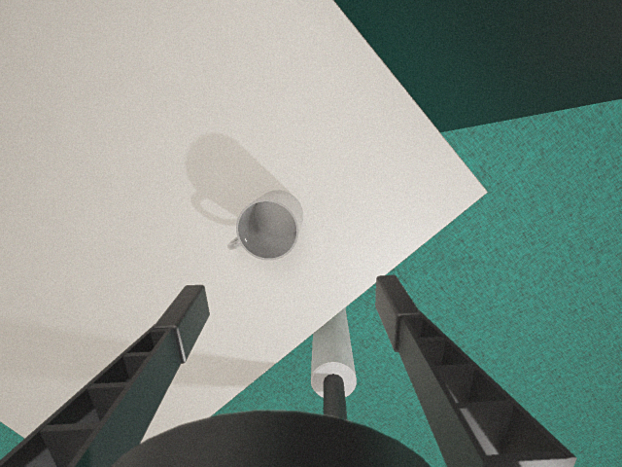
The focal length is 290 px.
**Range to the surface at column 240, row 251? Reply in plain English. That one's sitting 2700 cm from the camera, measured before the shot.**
2700 cm can't be right. It looks like about 51.8 cm.

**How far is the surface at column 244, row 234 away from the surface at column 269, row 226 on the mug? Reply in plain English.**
approx 8.2 cm

